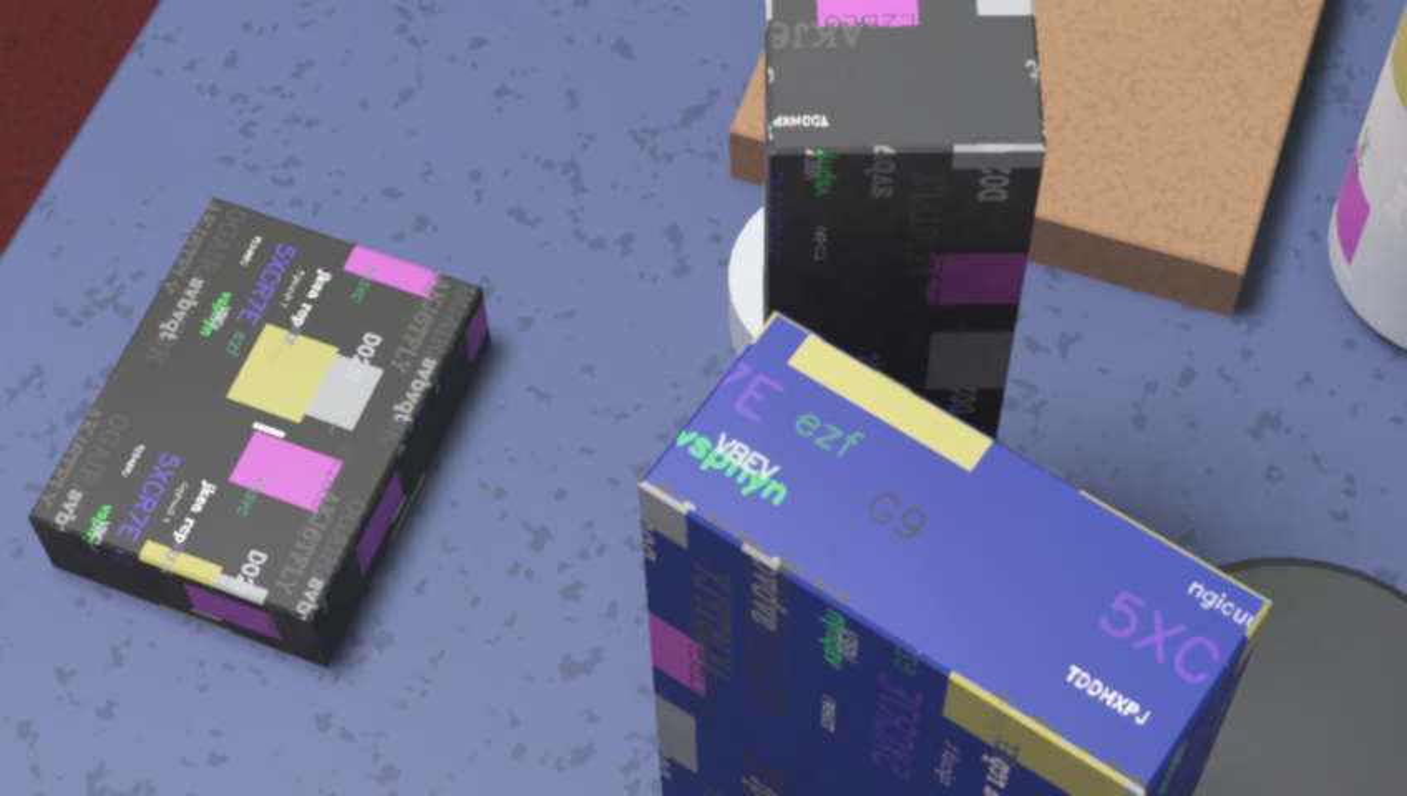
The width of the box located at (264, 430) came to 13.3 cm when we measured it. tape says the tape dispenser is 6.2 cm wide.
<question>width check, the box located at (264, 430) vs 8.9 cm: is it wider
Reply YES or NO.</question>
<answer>YES.</answer>
